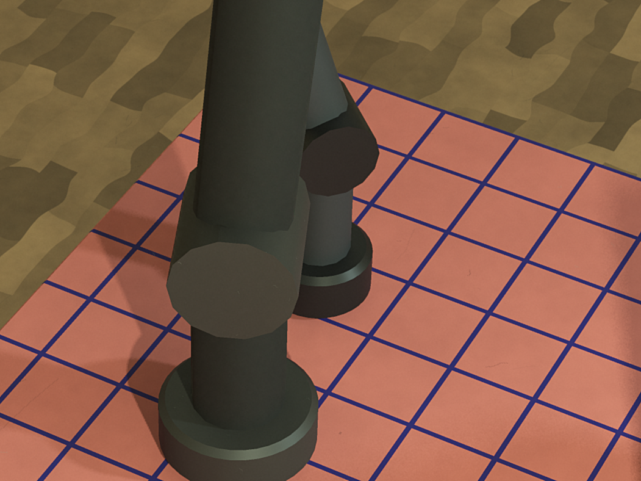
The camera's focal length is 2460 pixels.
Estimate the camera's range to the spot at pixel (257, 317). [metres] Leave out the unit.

1.33

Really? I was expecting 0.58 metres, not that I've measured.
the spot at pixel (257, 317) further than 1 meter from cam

yes

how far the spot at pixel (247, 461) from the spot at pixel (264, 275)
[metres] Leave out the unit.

0.14

